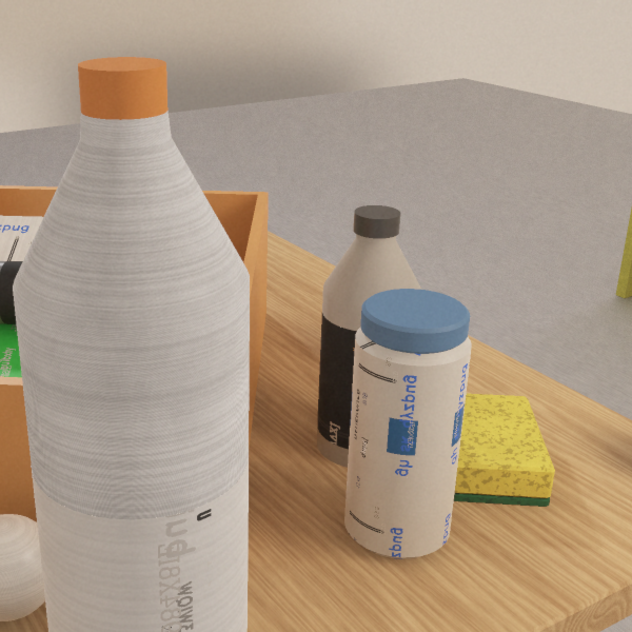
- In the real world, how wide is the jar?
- approximately 2.5 inches
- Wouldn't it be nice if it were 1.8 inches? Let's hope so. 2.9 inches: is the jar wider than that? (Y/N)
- N
